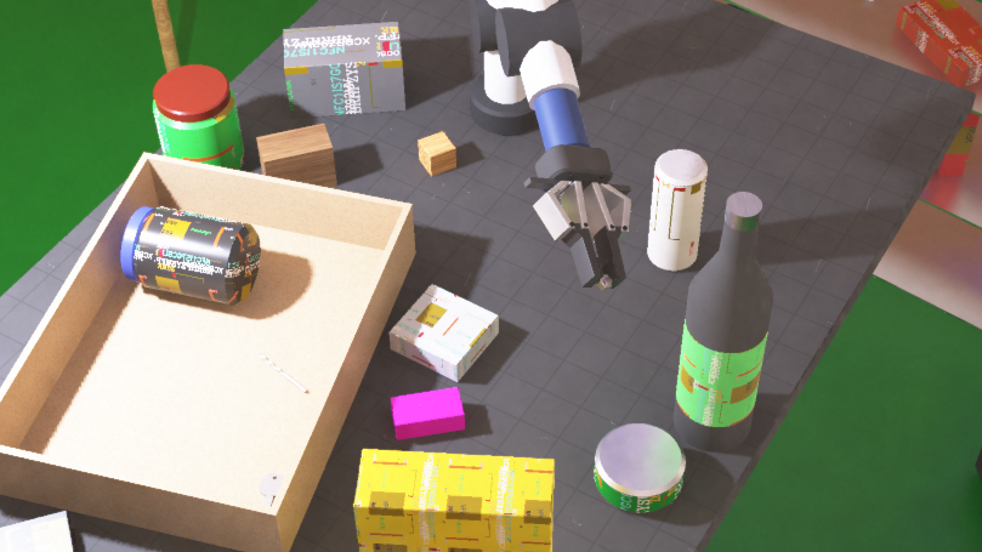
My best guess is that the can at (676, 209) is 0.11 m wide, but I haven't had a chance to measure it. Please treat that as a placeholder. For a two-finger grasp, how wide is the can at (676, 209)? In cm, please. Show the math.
Distance from the camera: about 165.1 cm
Edge pixels: (652, 207), (702, 212)
Apparent size = sqrt((702 - 652)^2 + (212 - 207)^2) = 50 px
Focal length: about 1610 px
Real size = distance from the camera * apparent size / focal length = 165.1 * 50 / 1610 = 5.1 cm
